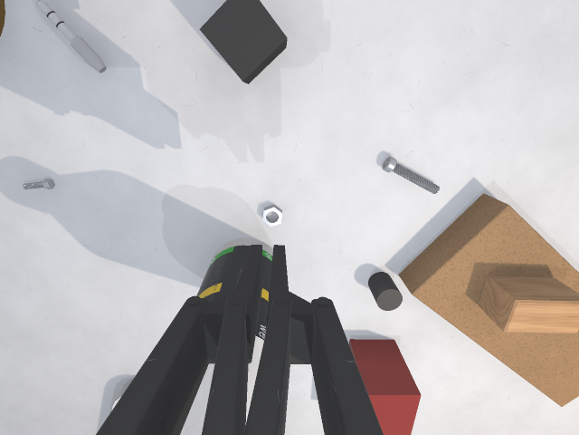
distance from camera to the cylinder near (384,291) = 270 mm
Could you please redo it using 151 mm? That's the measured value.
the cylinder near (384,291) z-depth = 151 mm
